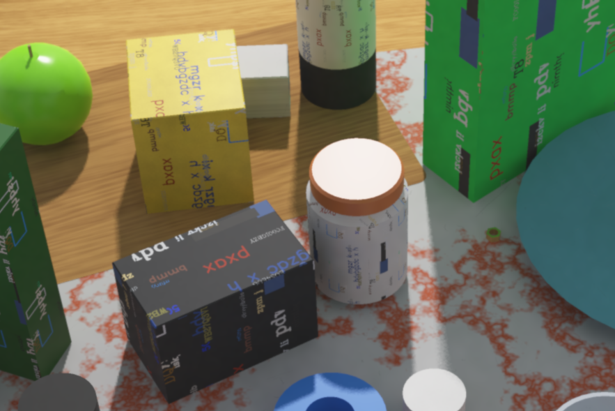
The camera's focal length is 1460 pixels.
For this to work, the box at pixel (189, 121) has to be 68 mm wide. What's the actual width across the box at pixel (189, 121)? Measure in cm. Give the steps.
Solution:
Distance ~ 100.2 cm
Edge pixels: (131, 127), (245, 115)
Size in the image = sqrt((245 - 131)**2 + (127 - 115)**2) = 115 px
True size = distance * size in the image / focal length = 100.2 * 115 / 1460 = 7.9 cm
